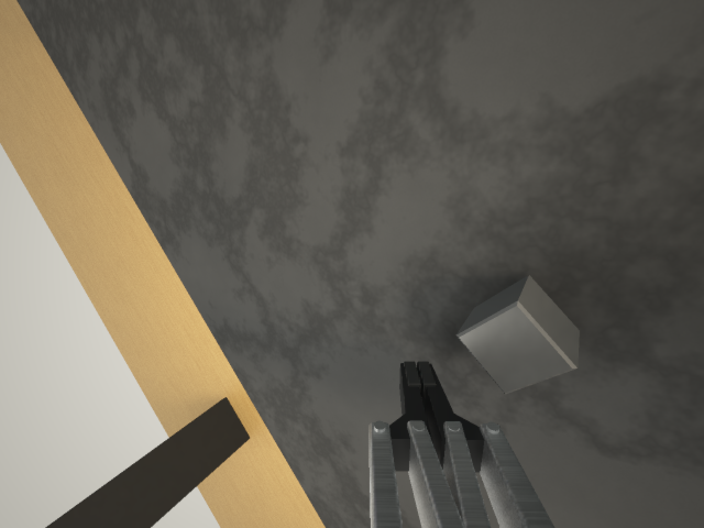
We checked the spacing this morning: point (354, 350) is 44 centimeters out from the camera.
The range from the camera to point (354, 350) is 44 centimeters.
